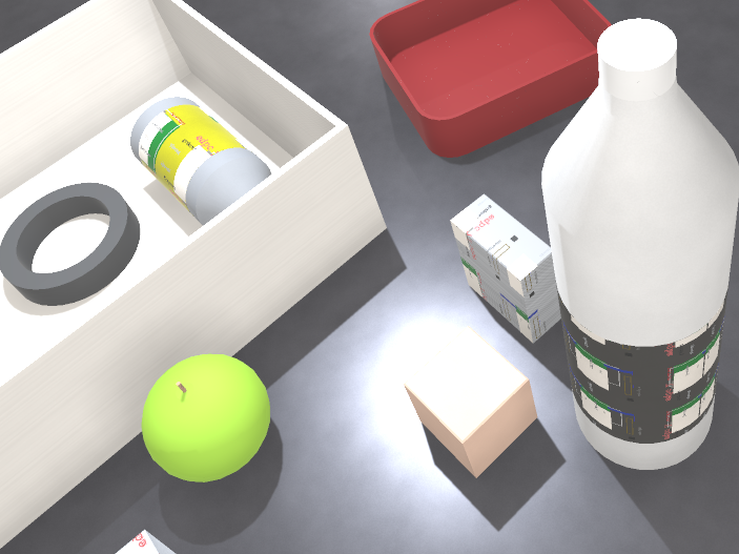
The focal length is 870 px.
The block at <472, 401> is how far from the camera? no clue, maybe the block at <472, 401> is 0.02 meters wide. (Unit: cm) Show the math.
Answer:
Actual size ~ 7.4 cm
Edge pixels: (432, 358), (514, 440)
Size in pixels = sqrt((514 - 432)**2 + (440 - 358)**2) = 116 px
Depth = focal length * actual size / size in pixels = 870 * 7.4 / 116 = 55.5 cm
